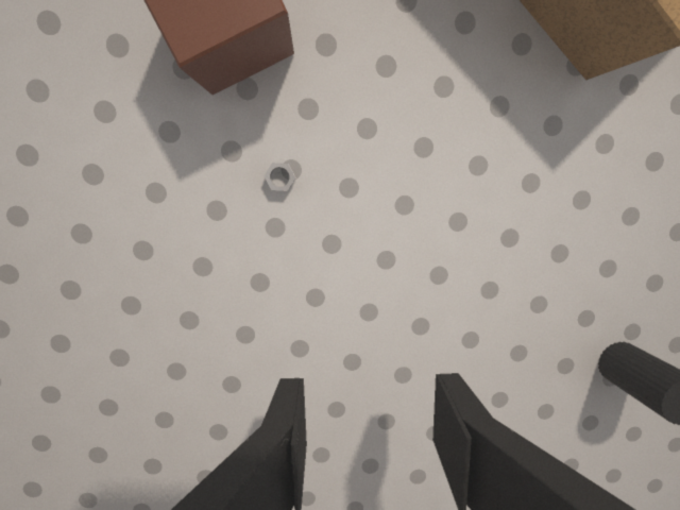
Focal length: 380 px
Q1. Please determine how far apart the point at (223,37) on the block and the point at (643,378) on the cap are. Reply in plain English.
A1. 18 cm

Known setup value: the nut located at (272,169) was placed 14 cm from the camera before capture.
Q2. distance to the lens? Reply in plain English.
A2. 14 cm from the camera.

